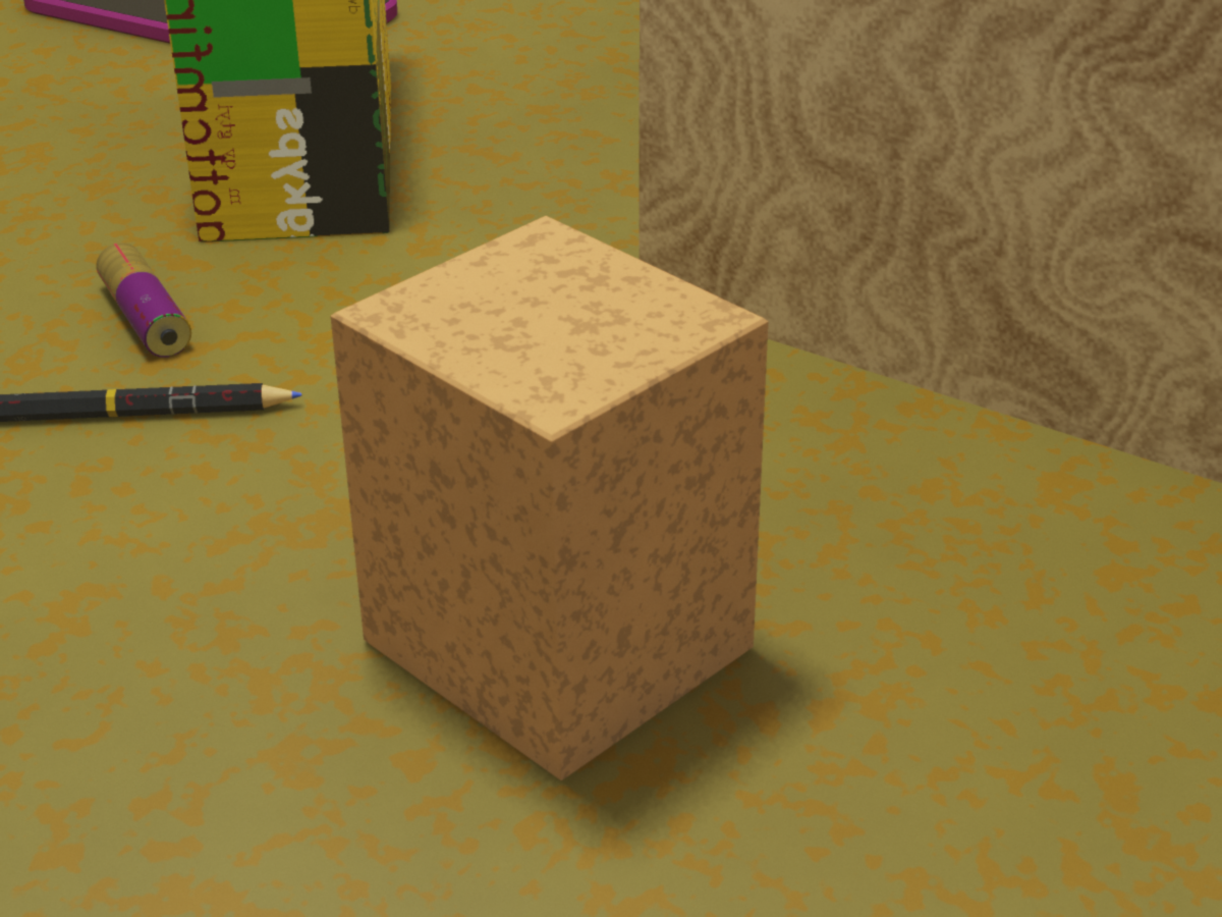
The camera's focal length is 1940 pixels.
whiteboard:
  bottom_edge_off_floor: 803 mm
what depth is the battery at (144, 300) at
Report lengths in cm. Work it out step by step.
True span ≈ 1.4 cm
Edge pixels: (123, 313), (163, 286)
Apparent span = √((163 - 123)² + (313 - 286)²) = 48 px
Depth = focal length · true span / apparent span = 1940 · 1.4 / 48 = 56.6 cm
